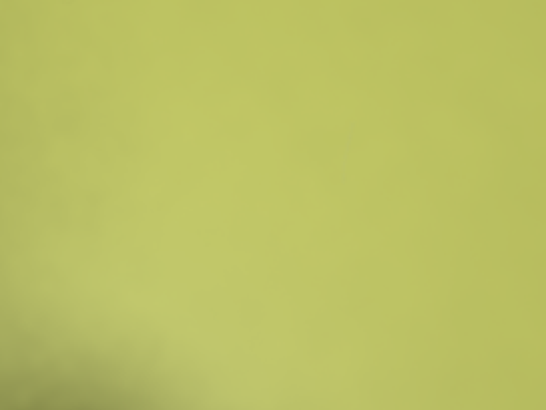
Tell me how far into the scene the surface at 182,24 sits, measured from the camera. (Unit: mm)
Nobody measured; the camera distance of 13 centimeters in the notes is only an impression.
200mm.
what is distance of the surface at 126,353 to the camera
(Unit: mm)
177mm.
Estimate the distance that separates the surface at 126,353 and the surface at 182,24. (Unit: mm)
86mm.
